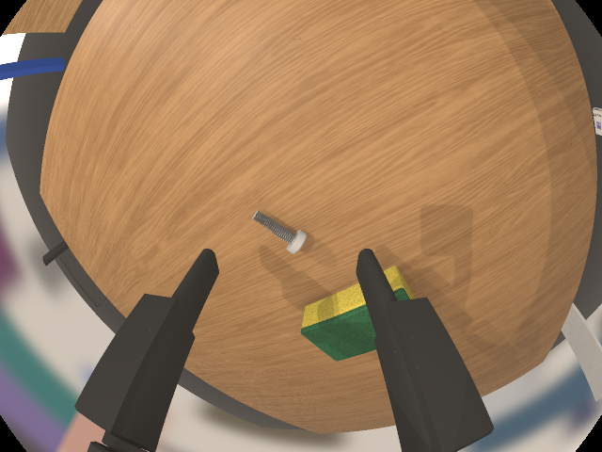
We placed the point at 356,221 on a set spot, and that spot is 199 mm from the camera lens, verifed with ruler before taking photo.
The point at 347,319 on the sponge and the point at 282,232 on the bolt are 107 mm apart.
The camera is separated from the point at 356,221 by 199 mm.
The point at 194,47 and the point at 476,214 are 317 mm apart.
